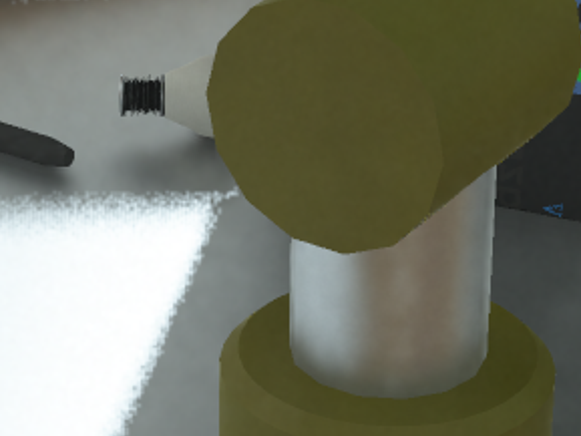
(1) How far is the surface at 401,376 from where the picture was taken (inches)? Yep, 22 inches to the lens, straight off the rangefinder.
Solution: 22
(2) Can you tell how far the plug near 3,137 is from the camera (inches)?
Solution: 27.7
